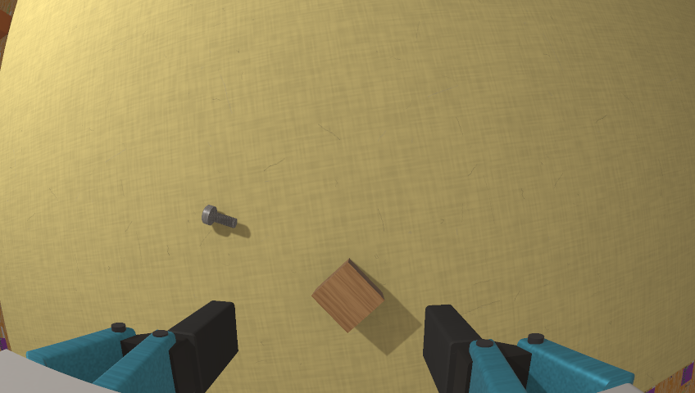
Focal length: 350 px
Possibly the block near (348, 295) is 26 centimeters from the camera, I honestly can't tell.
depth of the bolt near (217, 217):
25 centimeters.
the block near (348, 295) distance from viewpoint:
23 centimeters.
